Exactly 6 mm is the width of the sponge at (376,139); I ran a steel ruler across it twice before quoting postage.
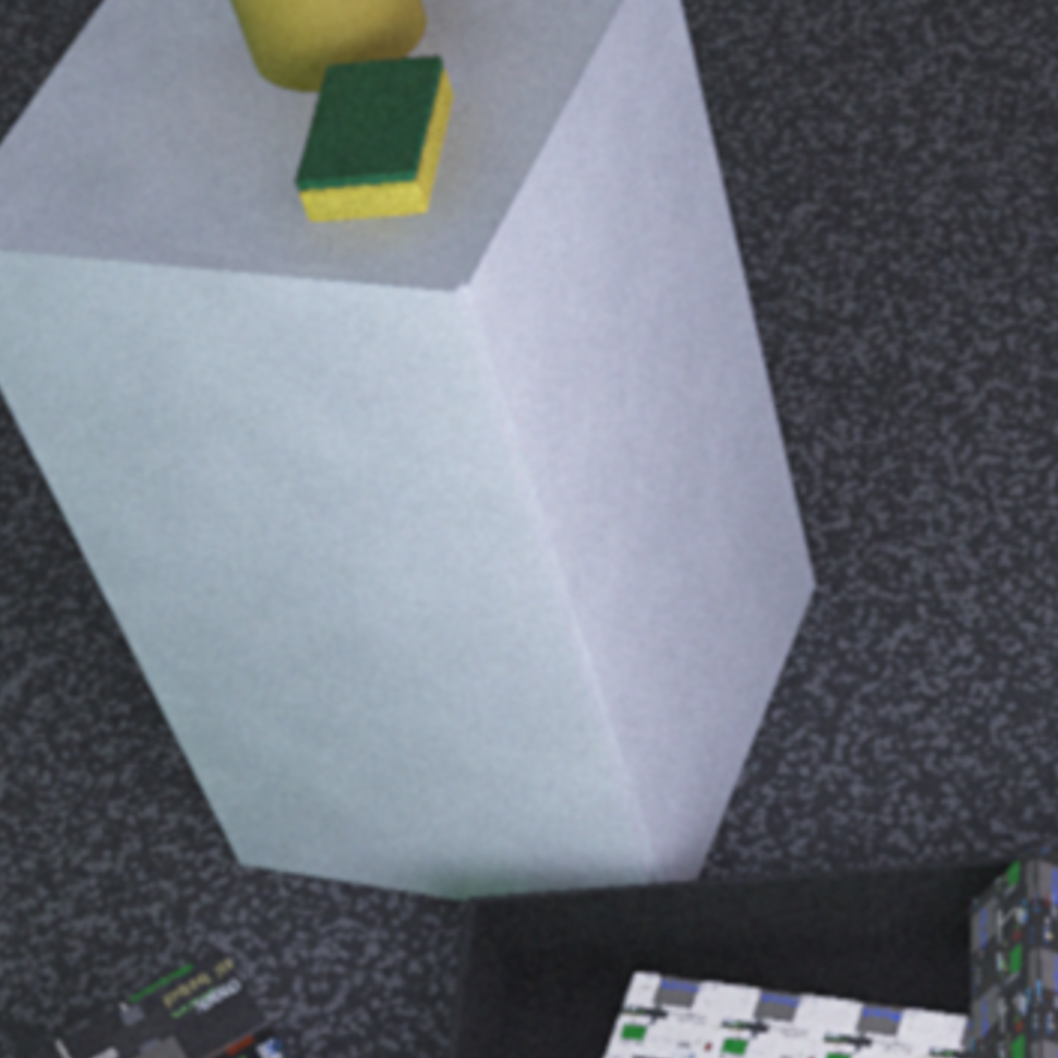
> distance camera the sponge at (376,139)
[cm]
approximately 133 cm
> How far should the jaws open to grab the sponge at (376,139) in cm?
6 mm can't be right. It looks like about 6 cm.
